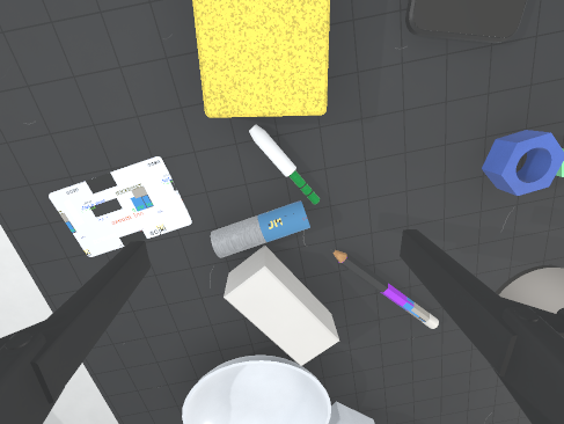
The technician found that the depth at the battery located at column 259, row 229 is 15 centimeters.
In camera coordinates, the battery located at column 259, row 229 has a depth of 15 centimeters.
